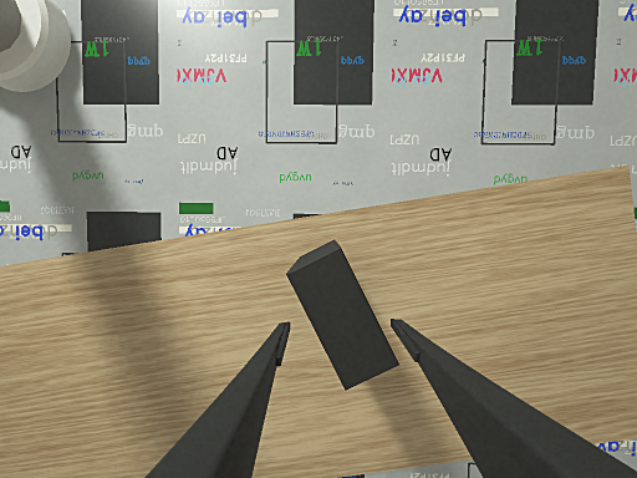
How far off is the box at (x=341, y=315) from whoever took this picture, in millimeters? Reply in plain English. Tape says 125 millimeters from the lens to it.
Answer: 125 millimeters from the camera.
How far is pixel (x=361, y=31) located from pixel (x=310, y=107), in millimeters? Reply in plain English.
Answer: I get 66 millimeters.
